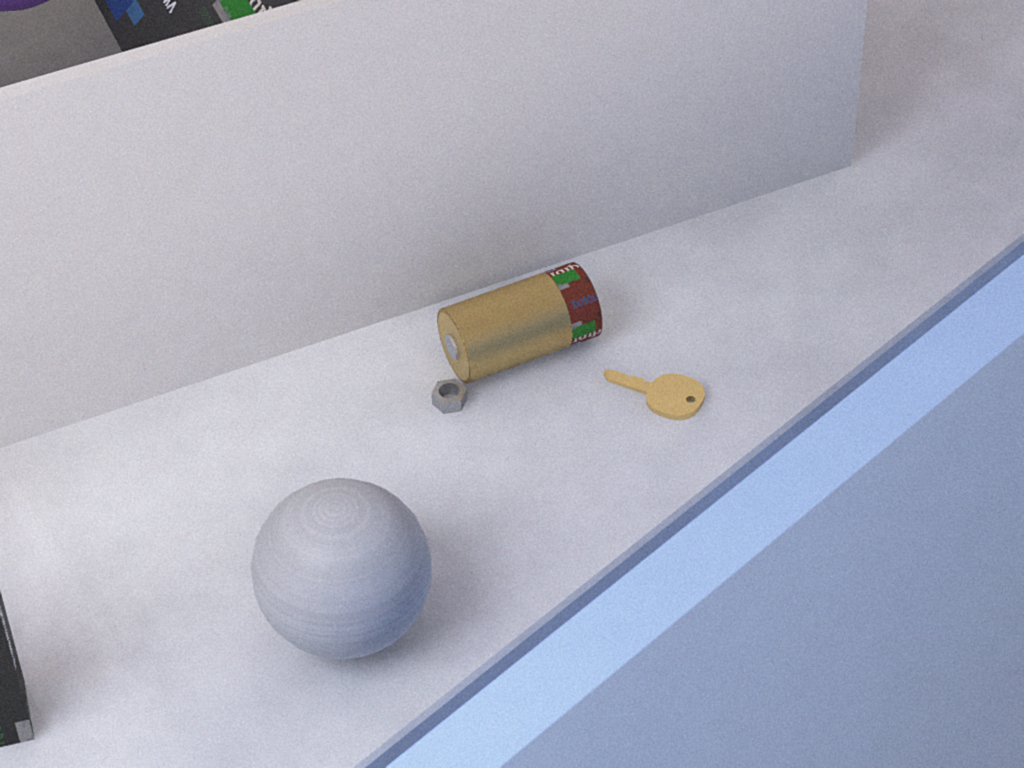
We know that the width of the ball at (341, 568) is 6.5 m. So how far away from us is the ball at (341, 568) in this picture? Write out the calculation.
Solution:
6.5 m can't be right, so I'll go by the picture.
True span ≈ 6.5 cm
Edge pixels: (251, 568), (431, 568)
Span in the image = 431 - 251 = 180 px
Focal length ≈ 2490 px
Depth = focal length * true span / span in the image = 2490 * 6.5 / 180 = 89.9 cm
